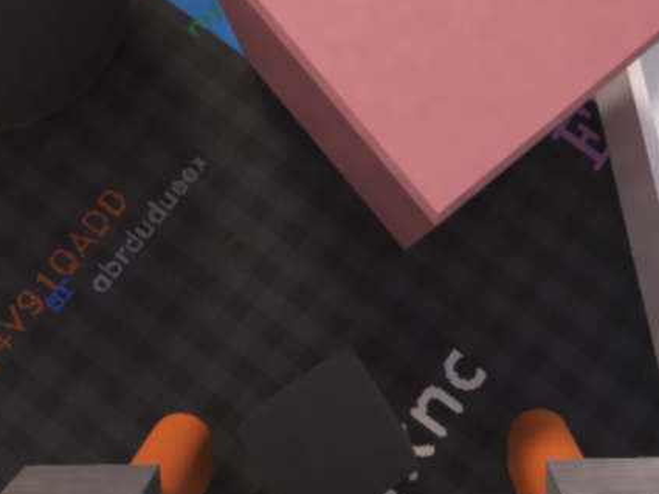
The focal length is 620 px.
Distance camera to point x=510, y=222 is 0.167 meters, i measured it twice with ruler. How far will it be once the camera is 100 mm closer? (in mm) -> 67 mm
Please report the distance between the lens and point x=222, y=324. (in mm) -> approx. 169 mm
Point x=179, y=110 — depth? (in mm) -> approx. 173 mm
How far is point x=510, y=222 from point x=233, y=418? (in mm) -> approx. 90 mm
